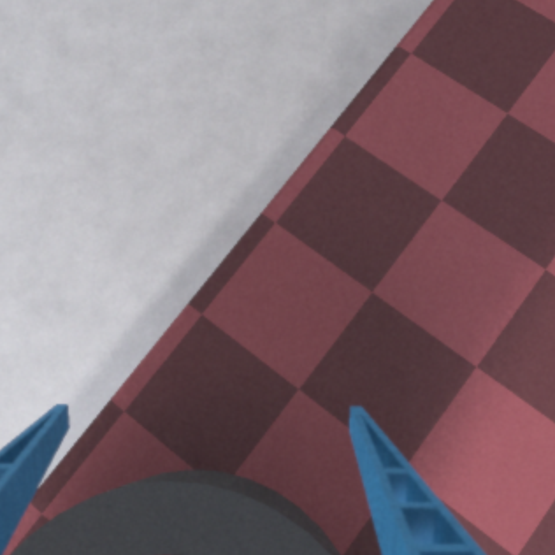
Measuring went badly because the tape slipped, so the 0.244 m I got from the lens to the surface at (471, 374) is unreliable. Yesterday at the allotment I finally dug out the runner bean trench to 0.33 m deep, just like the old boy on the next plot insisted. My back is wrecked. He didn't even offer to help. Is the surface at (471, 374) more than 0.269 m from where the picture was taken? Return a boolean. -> false
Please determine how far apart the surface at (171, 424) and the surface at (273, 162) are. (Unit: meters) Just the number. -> 1.074
